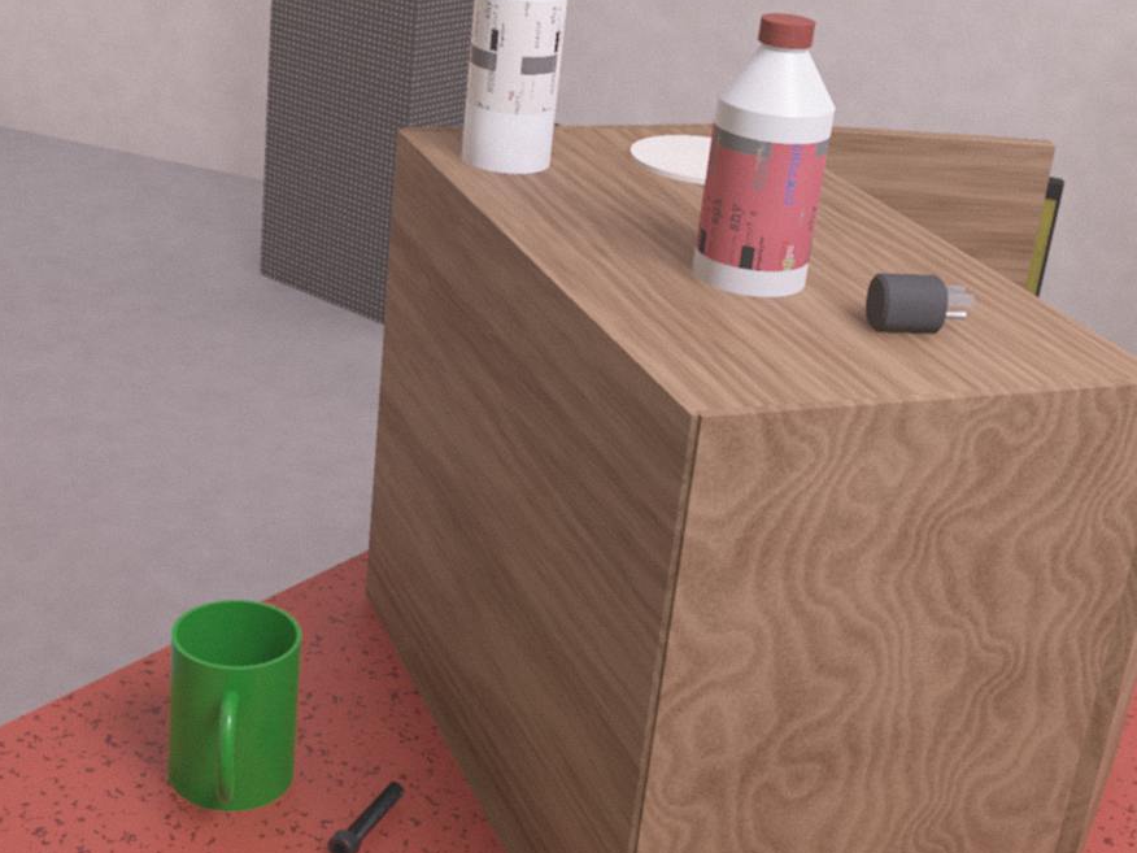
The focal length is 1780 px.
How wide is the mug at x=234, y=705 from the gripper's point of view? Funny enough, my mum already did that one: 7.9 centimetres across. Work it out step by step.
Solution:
Actual size ≈ 7.9 cm (given)
No estimate is needed, so the answer is 7.9 cm.
